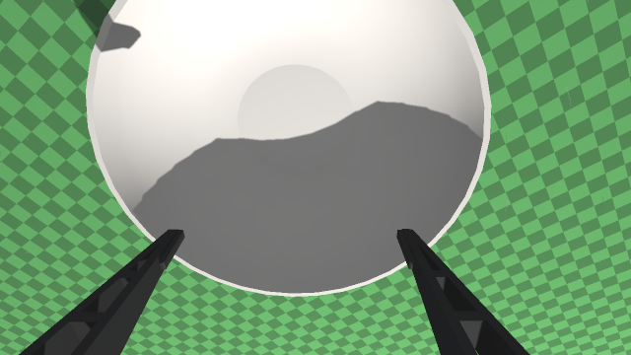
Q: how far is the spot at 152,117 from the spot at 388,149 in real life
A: about 143 millimeters
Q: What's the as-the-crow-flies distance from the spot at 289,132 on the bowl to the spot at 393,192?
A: about 80 millimeters
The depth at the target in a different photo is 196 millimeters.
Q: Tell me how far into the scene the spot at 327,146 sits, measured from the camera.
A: about 206 millimeters
